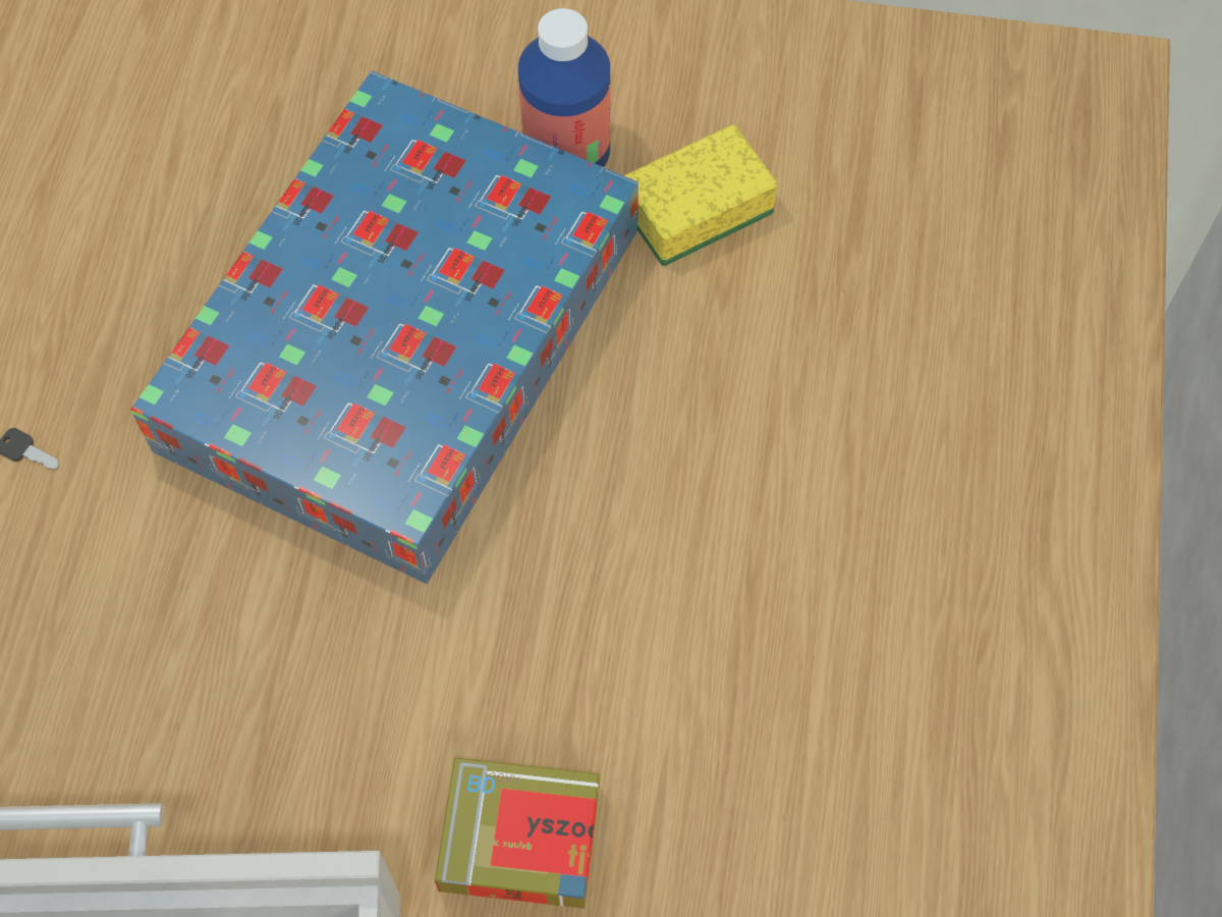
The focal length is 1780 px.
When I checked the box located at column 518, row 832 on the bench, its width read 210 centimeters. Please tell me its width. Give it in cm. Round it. That 210 centimeters doesn't fit this picture. I'd estimate 8 centimeters.
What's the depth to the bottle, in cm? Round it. about 110 centimeters
